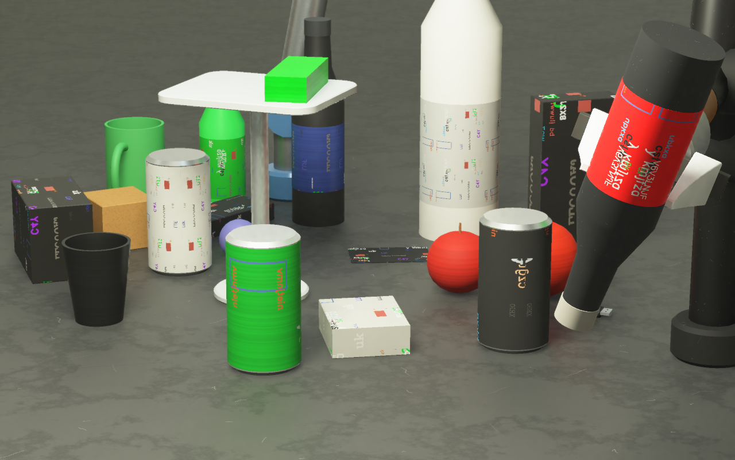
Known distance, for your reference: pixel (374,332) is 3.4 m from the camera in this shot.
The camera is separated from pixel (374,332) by 3.4 m.
